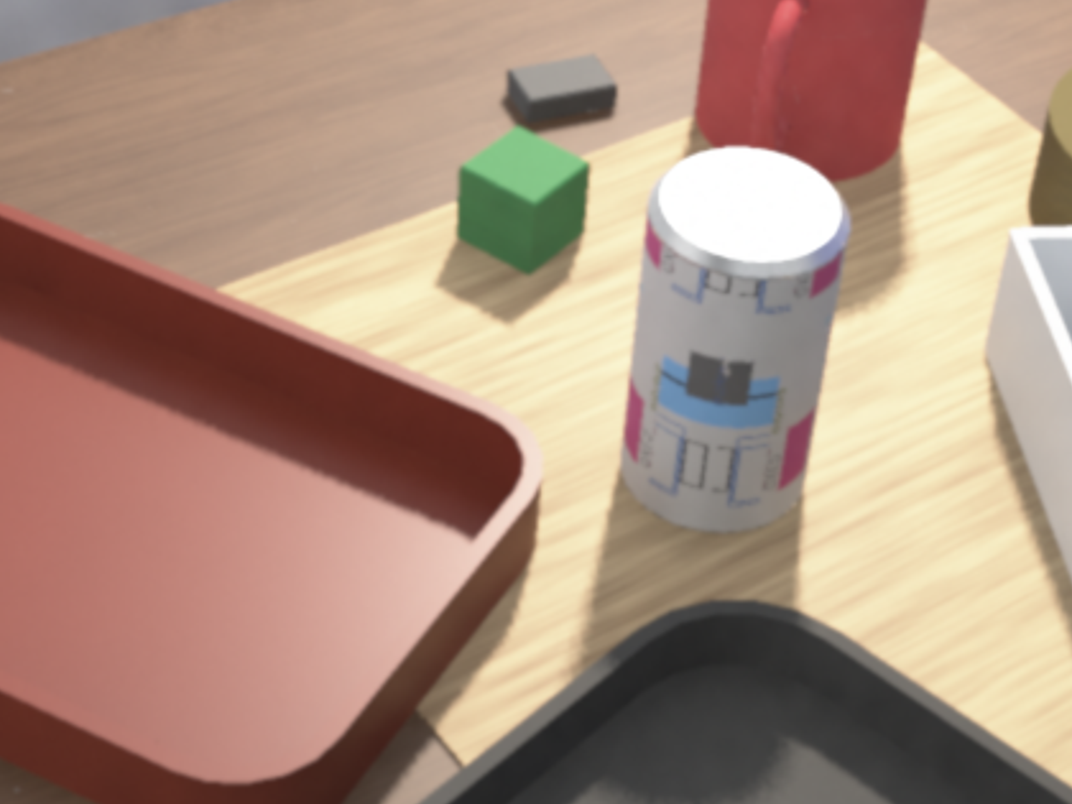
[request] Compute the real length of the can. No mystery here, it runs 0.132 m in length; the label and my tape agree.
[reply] 0.132 m
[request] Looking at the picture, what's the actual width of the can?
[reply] 0.064 m
